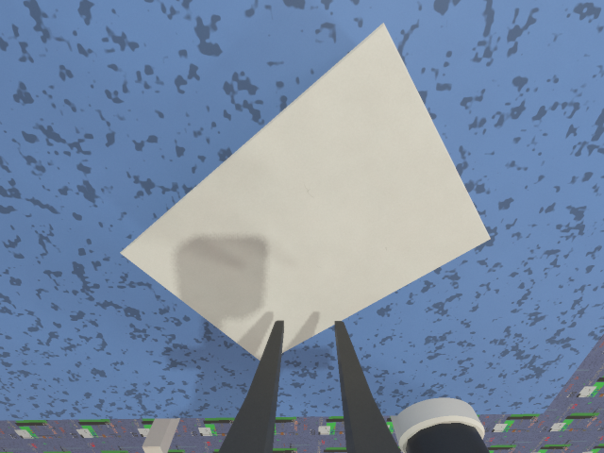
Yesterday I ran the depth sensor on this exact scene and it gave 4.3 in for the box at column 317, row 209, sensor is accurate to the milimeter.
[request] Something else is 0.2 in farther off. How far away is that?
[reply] 4.5 in.
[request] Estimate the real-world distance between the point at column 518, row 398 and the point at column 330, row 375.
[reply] 7.4 in.
